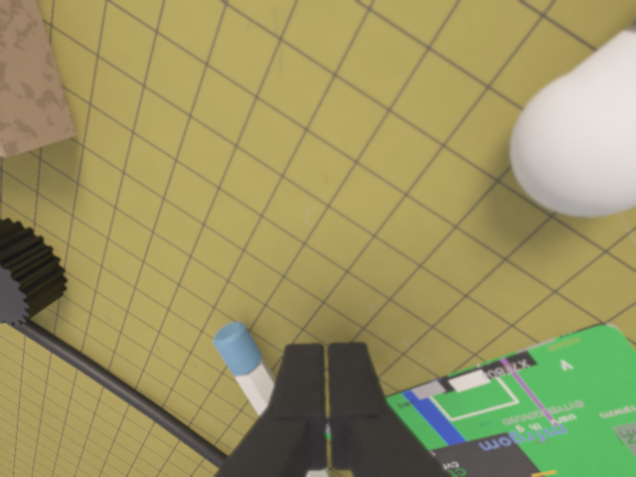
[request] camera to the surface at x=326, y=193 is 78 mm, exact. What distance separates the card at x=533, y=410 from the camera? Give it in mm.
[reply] 87 mm.
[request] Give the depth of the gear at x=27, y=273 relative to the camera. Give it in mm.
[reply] 105 mm.
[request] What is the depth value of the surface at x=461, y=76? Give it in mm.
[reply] 61 mm.
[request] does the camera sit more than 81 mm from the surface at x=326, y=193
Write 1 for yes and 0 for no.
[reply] 0
